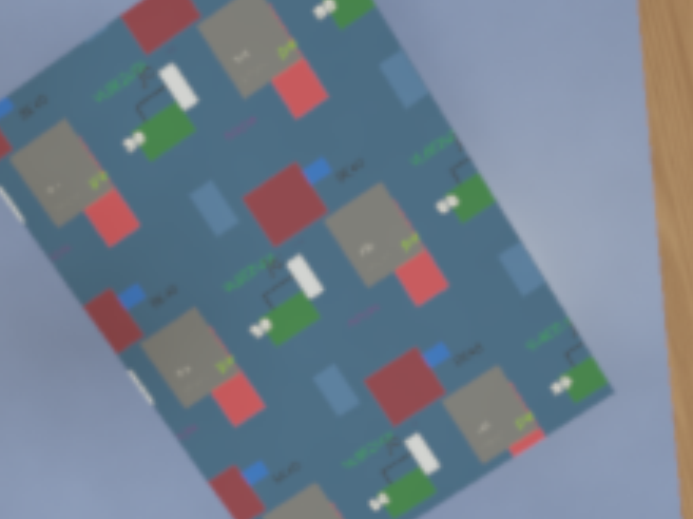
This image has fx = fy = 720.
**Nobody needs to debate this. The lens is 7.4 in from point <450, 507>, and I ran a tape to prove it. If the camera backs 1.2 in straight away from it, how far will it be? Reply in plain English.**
Going by the figure you gave, it's 8.6 in.

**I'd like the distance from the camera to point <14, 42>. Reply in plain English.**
6.5 in from the camera.

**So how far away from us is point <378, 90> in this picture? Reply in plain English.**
That's 6.7 in.

